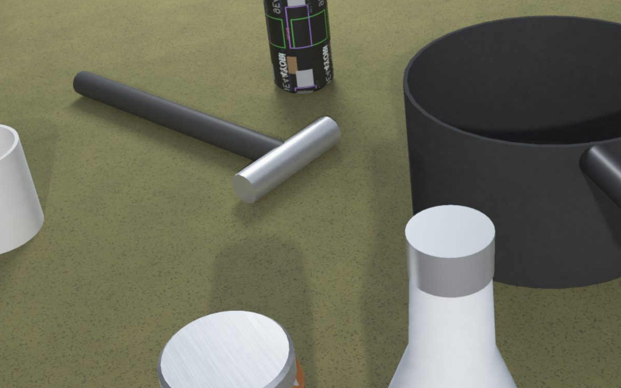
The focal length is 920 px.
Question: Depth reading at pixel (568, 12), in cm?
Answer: 100.3 centimetres

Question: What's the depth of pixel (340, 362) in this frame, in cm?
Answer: 59.1 centimetres

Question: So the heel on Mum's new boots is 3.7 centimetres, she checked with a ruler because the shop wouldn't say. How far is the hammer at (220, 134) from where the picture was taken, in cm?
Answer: 81.2 centimetres

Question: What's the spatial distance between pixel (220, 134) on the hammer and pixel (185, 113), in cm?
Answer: 5.1 centimetres

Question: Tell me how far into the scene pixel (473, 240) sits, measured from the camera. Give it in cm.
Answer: 30.6 centimetres

